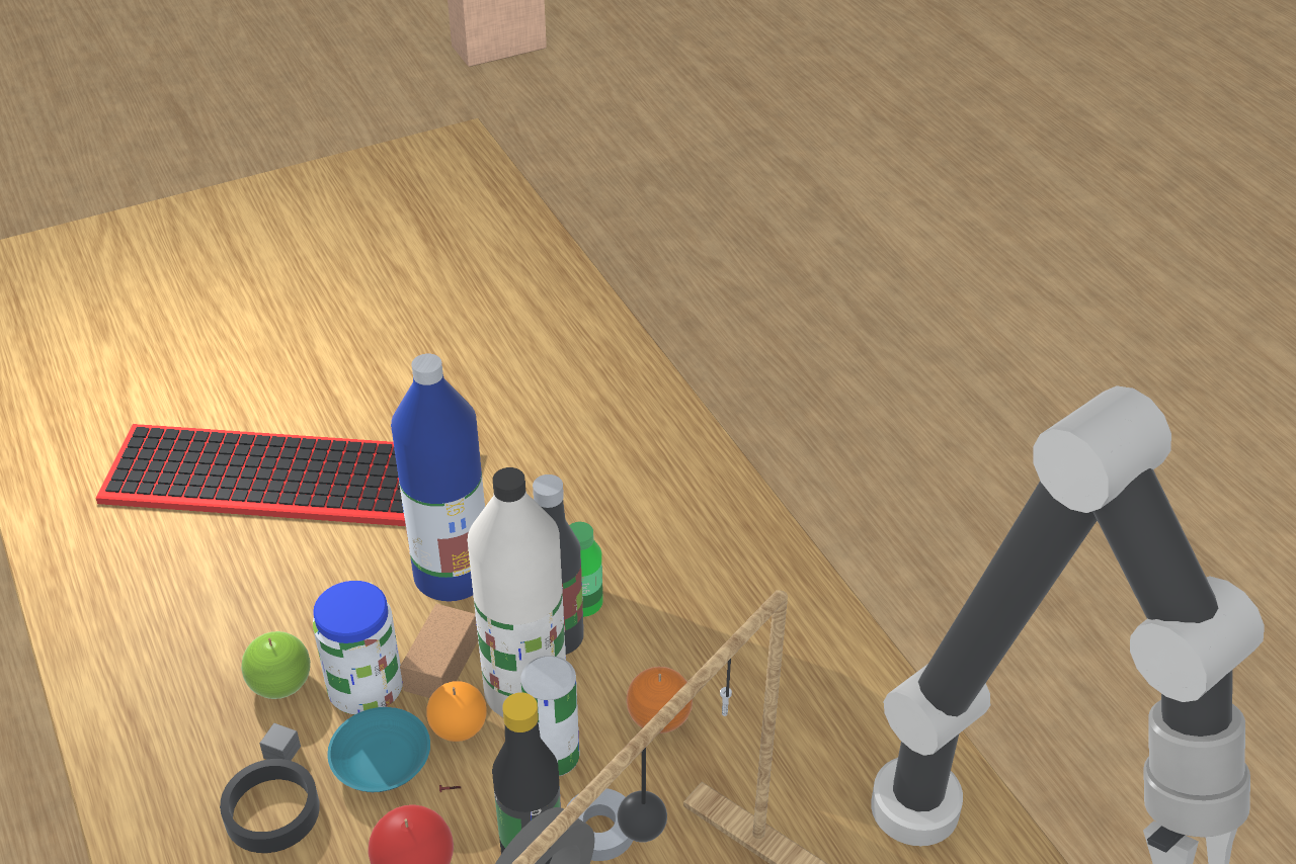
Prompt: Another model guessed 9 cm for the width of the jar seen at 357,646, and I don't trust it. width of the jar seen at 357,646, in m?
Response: 0.08

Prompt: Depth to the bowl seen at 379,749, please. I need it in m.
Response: 1.59

